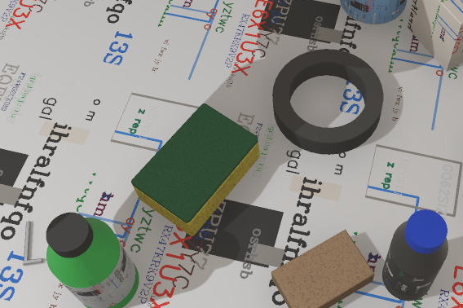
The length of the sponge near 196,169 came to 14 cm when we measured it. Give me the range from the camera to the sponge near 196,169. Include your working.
Physical span = 14.0 cm (given)
Opposite edges: (159, 212), (234, 122)
Apparent span = sqrt((234 - 159)^2 + (212 - 122)^2) = 117 px
Focal length: about 690 px
Distance = focal length * physical span / apparent span = 690 * 14.0 / 117 = 82.6 cm
